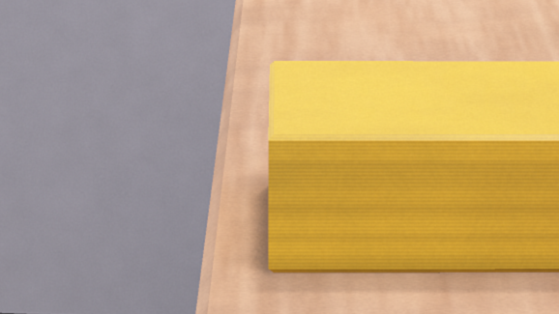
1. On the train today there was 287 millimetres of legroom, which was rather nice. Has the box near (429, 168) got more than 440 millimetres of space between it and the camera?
Yes
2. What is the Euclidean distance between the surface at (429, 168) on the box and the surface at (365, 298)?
My estimate is 25 millimetres.
